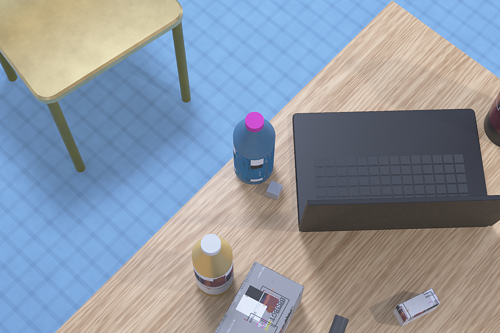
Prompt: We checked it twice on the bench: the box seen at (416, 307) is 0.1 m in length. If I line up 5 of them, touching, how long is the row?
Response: That comes to 0.5 m.

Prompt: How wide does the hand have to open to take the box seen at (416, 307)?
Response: 0.04 m

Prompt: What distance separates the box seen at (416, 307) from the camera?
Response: That's 1.9 m.

